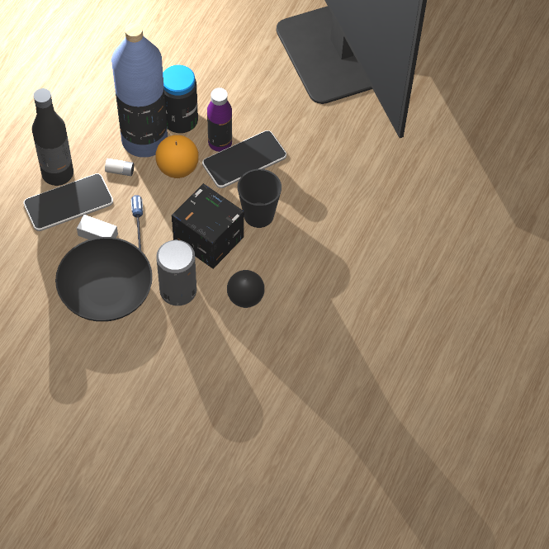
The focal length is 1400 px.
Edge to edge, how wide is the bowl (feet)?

About 0.6 ft.

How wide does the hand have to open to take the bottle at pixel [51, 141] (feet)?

About 0.2 ft.

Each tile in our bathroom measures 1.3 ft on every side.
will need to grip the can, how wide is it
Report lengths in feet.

About 0.2 ft.

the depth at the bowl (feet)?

About 8.2 ft.

